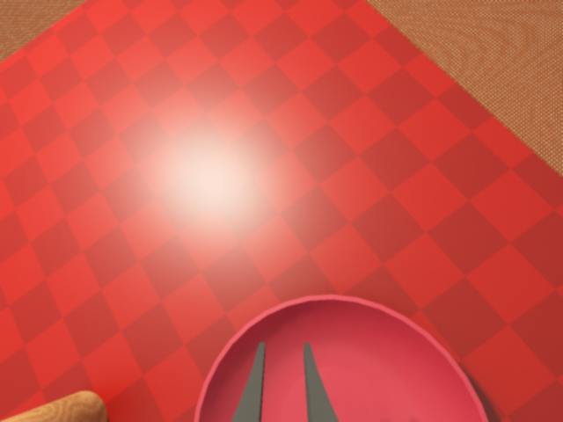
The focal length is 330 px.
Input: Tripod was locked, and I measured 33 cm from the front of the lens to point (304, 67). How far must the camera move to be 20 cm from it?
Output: 13 cm
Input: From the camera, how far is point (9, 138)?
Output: 37 cm
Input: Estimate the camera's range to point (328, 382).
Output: 25 cm
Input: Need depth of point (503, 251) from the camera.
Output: 26 cm
